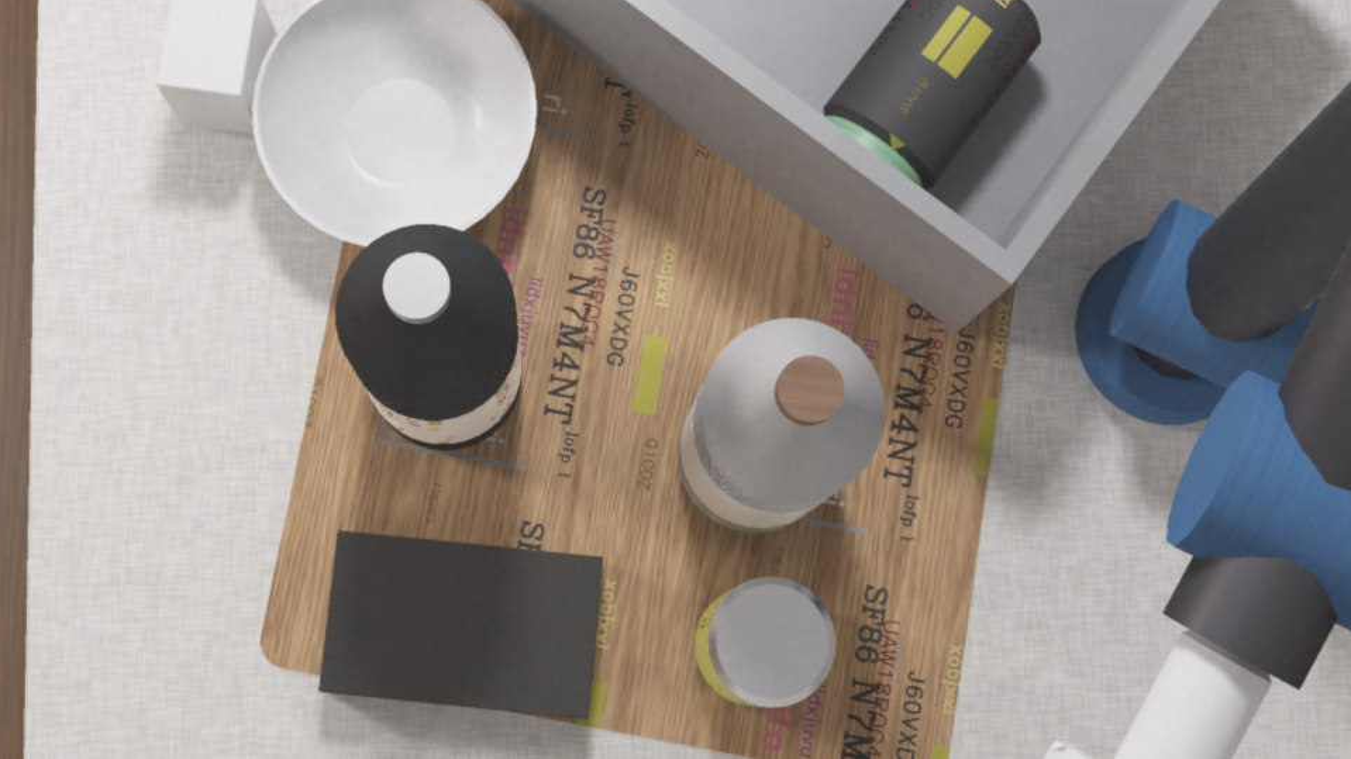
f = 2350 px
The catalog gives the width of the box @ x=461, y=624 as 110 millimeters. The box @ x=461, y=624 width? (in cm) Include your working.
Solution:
Real span ≈ 11.0 cm (your figure)
No estimate is needed, so the answer is 11.0 cm.
